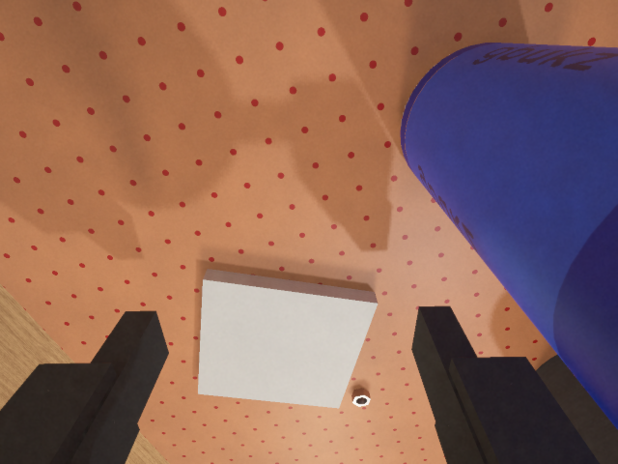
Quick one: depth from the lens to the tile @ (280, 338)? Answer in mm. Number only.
174

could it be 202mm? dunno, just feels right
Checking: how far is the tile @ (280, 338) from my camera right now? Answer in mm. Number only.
174

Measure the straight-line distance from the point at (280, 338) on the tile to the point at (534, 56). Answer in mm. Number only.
149

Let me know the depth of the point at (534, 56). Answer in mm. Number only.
78

